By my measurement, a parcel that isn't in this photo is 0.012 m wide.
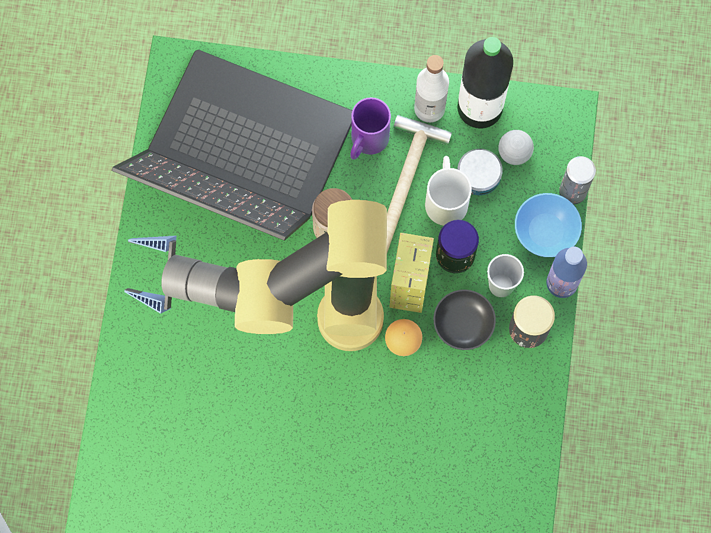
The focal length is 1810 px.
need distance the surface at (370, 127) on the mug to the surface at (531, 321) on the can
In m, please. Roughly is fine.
0.5 m.
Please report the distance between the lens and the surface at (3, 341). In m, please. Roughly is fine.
4.3 m.
